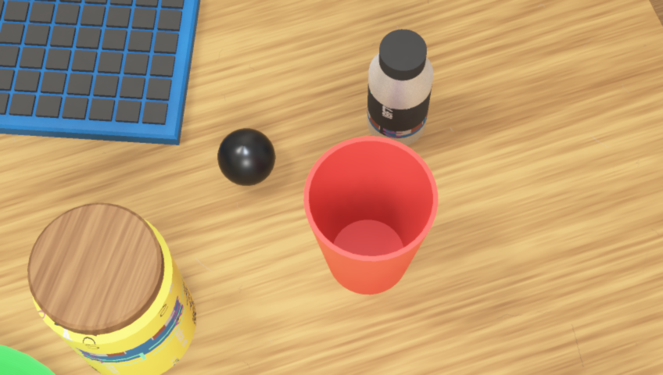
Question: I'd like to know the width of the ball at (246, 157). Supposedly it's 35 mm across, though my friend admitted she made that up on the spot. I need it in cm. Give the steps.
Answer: Distance ≈ 70.2 cm
Edges: (217, 157), (274, 157)
Span in pixels = 274 − 217 = 57 px
Focal length ≈ 1040 px
Real span = distance × span in pixels / focal length = 70.2 × 57 / 1040 = 3.8 cm
